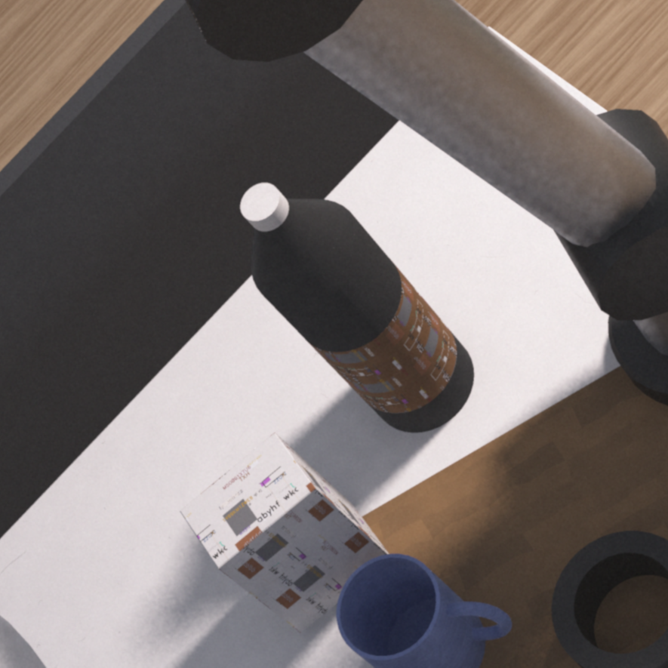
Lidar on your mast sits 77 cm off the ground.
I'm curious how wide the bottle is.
9 cm

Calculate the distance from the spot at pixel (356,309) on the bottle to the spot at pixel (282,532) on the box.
17 cm

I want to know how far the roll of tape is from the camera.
167 cm

